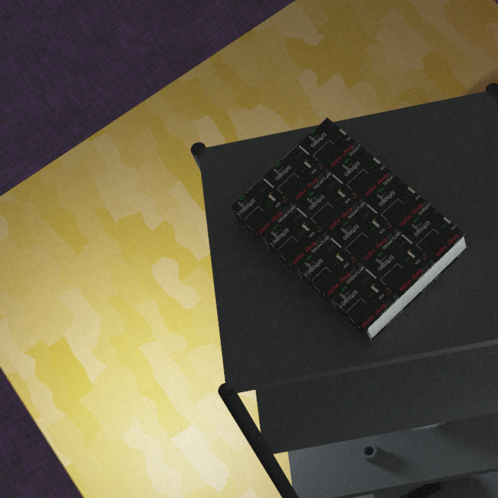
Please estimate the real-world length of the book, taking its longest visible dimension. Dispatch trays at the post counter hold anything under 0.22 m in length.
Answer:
0.22 m
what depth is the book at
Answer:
2.14 m
